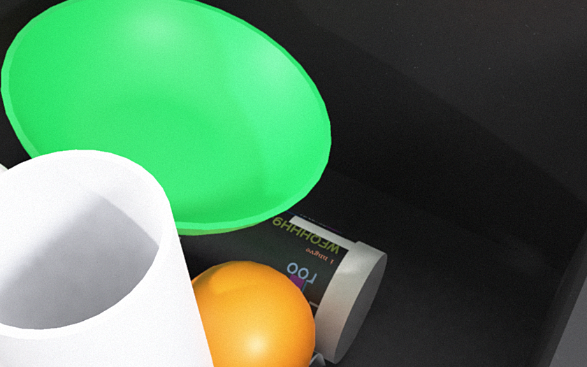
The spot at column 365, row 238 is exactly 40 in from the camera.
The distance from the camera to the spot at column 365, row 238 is 40 in.
